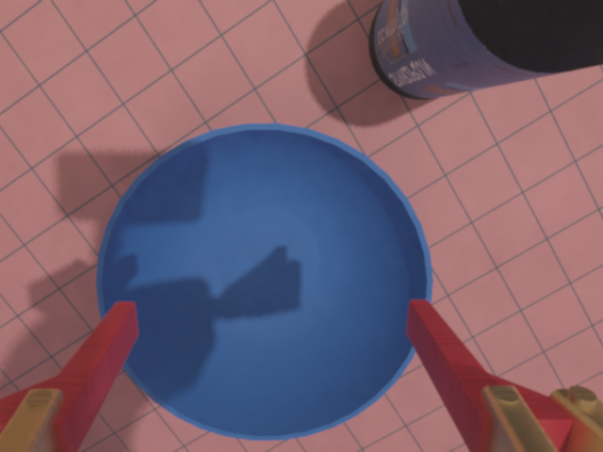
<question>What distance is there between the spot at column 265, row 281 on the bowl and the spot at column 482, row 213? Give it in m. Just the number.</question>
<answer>0.143</answer>
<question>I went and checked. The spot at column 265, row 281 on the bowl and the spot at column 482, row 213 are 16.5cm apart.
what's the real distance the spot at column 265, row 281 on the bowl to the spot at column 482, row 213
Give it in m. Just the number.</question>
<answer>0.165</answer>
